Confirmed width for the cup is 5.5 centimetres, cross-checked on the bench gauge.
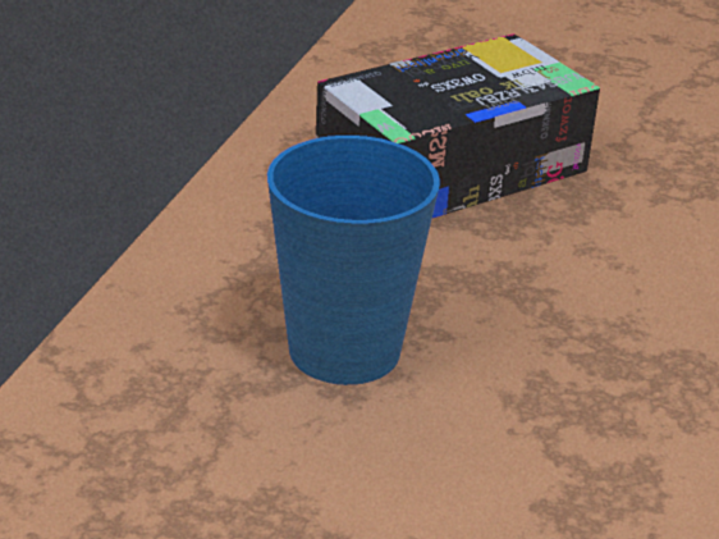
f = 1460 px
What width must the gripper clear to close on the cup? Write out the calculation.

Actual size = 5.5 cm (as stated)
Answer: 5.5 cm
